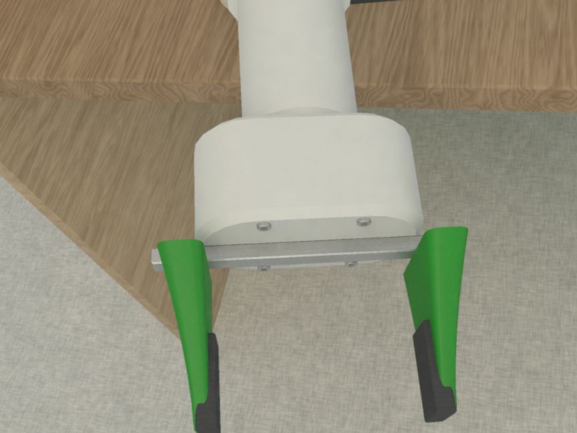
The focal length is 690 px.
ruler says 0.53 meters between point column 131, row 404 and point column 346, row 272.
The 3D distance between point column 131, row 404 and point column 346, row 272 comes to 0.53 meters.
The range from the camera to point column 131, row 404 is 1.45 meters.
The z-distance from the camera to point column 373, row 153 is 0.27 meters.
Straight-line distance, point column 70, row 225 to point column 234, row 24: 0.46 meters.
